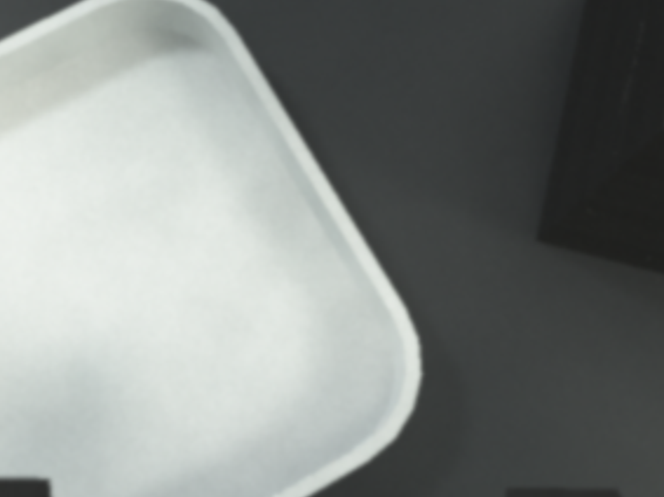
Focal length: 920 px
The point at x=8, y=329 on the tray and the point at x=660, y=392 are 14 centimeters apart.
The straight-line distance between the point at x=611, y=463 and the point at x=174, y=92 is 12 centimeters.
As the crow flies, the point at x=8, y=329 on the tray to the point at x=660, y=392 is 14 centimeters.
